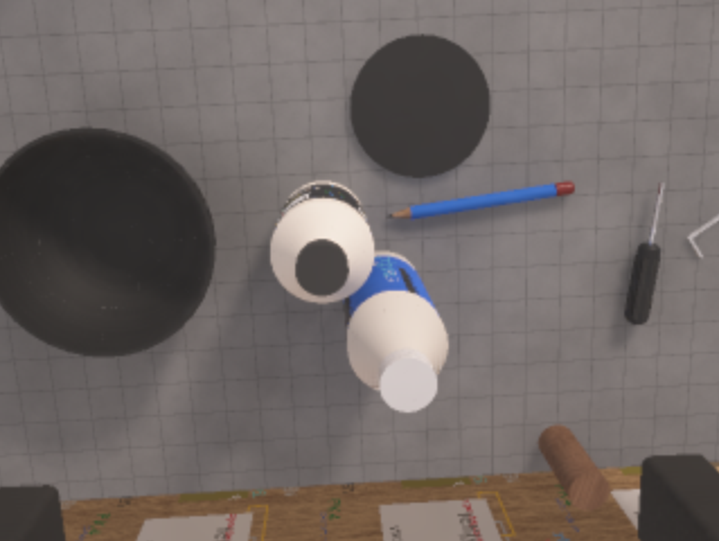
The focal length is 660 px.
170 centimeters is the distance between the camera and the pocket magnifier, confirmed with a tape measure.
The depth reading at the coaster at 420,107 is 47.2 centimeters.
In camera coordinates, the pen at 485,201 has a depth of 48.7 centimeters.
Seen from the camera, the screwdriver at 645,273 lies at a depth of 50.1 centimeters.
